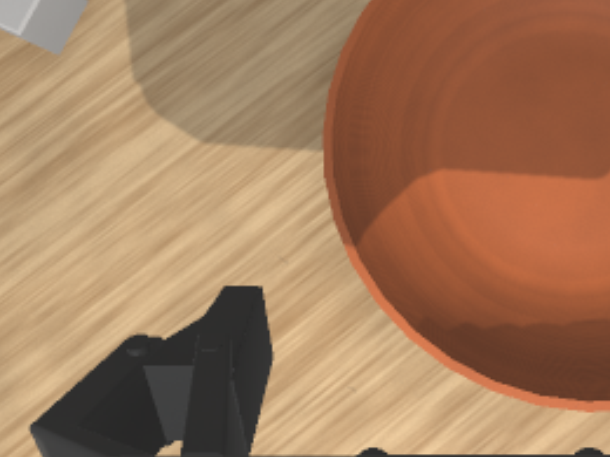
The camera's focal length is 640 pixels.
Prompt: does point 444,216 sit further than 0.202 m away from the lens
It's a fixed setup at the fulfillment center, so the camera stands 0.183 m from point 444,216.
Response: no

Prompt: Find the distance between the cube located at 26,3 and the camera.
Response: 0.203 m

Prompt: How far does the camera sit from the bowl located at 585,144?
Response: 0.175 m

